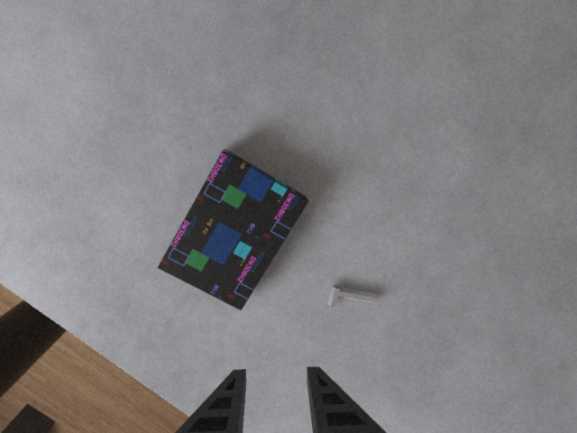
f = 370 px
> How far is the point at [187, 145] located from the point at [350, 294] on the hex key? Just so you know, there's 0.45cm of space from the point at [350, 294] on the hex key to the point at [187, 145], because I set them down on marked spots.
Roughly 17cm. The 0.45cm figure must have the wrong number or unit.
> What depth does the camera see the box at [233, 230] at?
Roughly 26.6cm.
